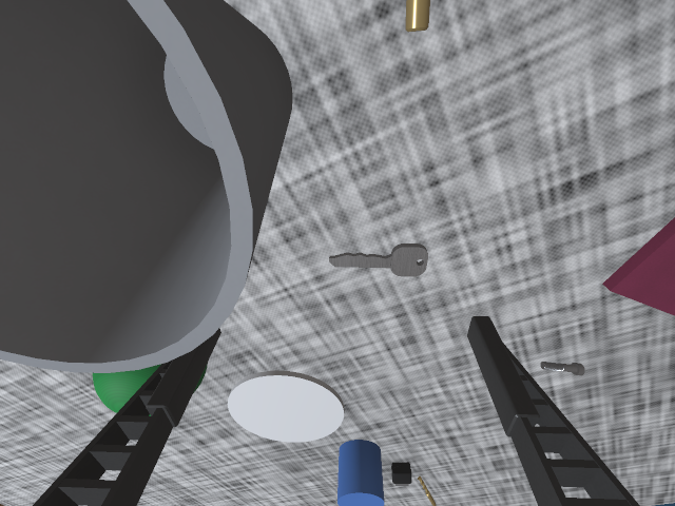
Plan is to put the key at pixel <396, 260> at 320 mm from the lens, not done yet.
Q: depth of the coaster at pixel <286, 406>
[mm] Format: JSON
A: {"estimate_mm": 244}
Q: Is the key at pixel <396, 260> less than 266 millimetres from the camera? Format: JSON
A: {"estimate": true}
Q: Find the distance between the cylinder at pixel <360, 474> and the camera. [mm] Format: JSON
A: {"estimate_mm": 251}
